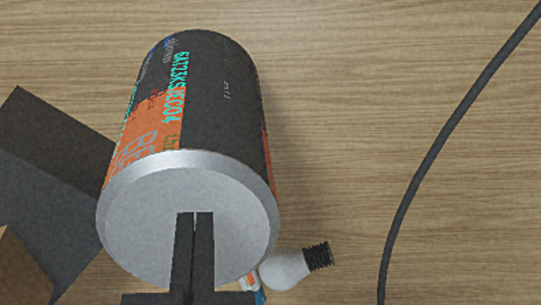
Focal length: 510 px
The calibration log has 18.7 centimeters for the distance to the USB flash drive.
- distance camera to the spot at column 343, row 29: 27 centimeters
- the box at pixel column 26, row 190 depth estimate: 24.2 centimeters
